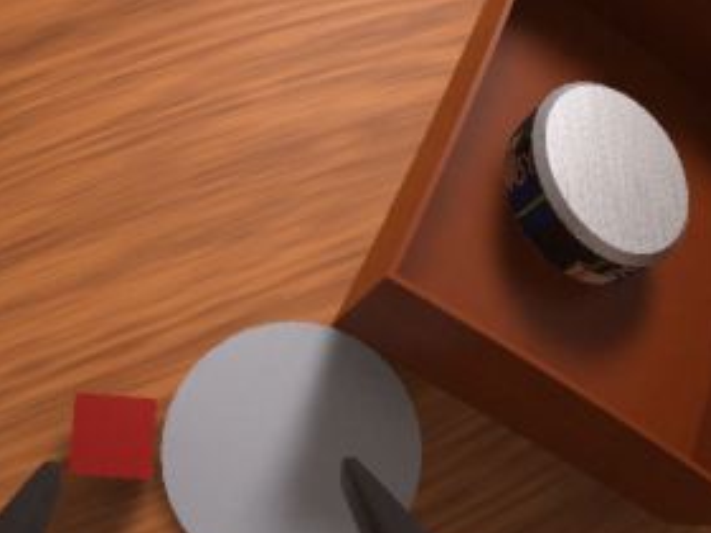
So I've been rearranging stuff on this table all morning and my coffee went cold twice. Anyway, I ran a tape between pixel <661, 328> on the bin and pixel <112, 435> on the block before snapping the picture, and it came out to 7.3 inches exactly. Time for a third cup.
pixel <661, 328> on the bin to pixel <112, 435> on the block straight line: 7.3 inches.
